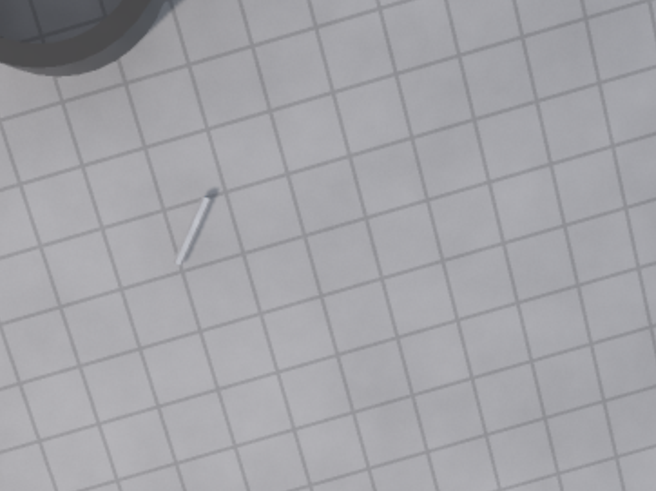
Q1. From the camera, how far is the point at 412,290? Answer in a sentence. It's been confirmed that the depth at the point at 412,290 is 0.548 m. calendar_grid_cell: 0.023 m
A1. The distance from the camera to the point at 412,290 is 0.548 m.

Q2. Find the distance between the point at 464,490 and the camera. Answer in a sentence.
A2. The distance between the lens and the point at 464,490 is 0.567 m.

